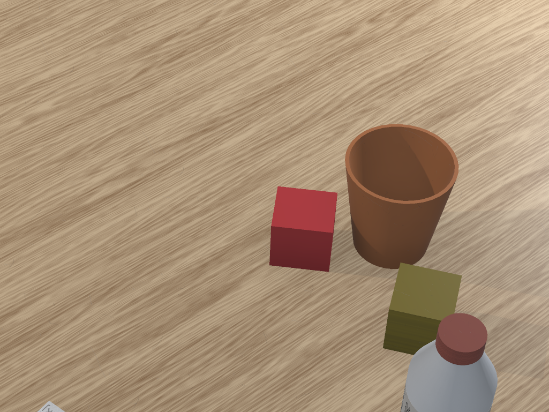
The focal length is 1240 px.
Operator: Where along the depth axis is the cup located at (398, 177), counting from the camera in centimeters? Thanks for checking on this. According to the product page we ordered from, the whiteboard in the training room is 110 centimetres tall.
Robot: 98.8 centimetres
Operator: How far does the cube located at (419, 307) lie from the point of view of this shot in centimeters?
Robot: 88.9 centimetres
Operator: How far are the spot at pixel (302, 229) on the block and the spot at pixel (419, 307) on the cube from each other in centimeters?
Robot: 11.1 centimetres
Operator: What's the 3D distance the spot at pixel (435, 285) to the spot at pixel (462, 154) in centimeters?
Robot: 19.8 centimetres
